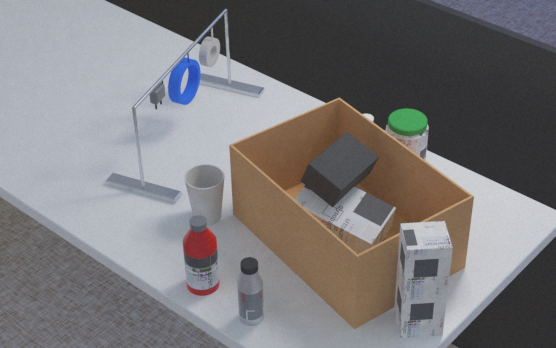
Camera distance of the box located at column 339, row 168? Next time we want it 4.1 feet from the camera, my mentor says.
6.3 feet.
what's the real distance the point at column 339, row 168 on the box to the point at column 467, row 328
3.5 feet.
